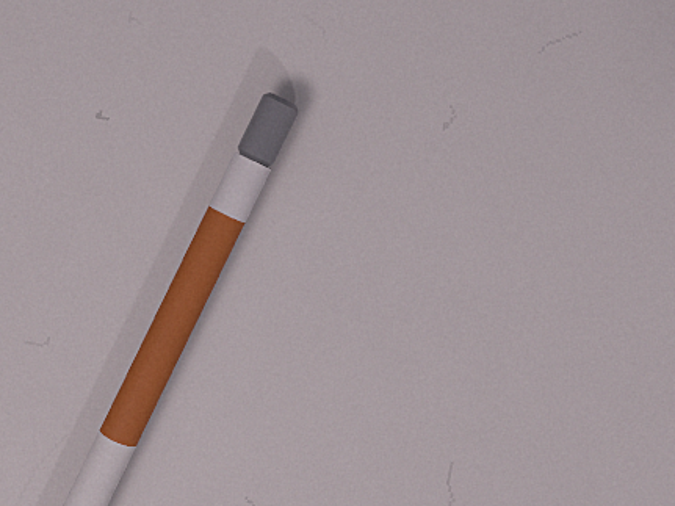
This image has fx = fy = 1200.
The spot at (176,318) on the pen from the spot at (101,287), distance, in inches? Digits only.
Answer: 0.8
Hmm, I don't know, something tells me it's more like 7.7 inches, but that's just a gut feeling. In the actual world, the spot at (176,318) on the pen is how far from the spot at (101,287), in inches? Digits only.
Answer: 0.8
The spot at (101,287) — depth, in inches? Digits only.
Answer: 9.8
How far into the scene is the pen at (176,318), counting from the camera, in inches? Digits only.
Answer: 9.4
